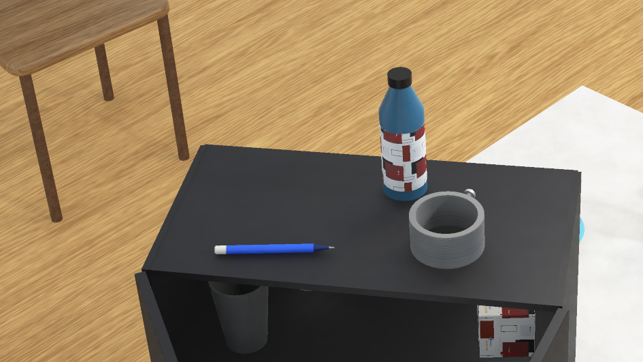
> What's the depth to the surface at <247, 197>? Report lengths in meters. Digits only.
2
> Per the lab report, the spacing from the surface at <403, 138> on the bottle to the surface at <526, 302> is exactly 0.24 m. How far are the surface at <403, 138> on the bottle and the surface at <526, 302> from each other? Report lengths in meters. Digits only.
0.24
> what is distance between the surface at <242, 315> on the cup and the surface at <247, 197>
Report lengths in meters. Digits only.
0.14
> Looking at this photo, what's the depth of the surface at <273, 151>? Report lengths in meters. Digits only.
1.9
